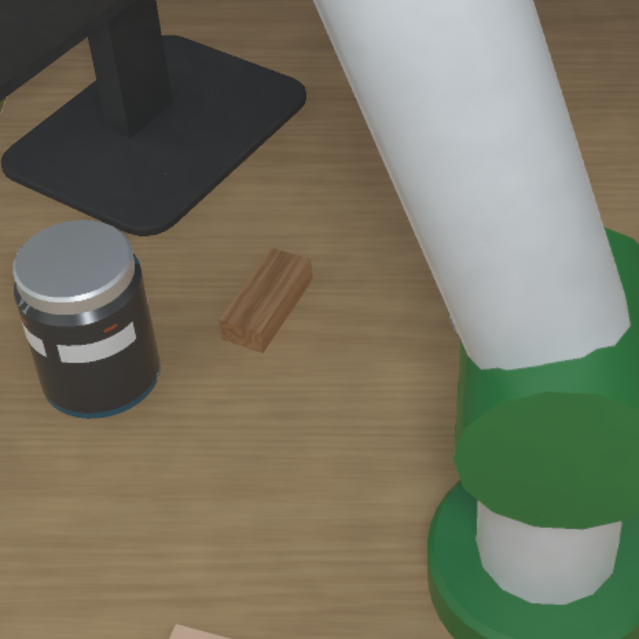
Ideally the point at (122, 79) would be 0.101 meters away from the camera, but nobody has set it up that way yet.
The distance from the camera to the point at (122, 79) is 1.069 meters.
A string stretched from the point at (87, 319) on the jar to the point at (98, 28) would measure 0.268 meters.
